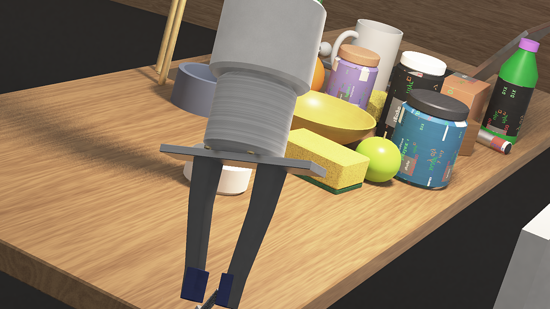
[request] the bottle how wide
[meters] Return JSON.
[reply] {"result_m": 0.06}
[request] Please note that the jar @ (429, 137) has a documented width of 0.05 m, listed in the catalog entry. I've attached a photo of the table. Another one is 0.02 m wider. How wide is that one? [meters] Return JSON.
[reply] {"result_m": 0.07}
